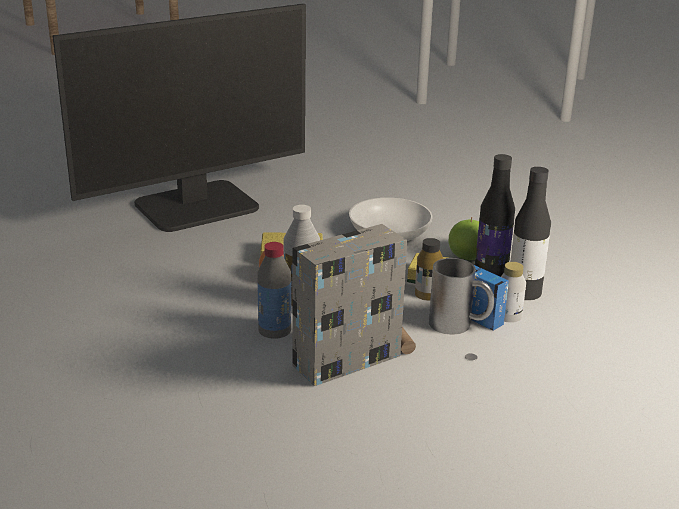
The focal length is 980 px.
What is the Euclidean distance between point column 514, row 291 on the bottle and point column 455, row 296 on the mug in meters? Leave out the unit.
0.11
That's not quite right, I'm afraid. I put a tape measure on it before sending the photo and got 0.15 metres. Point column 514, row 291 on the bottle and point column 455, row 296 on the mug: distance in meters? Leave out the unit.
0.15
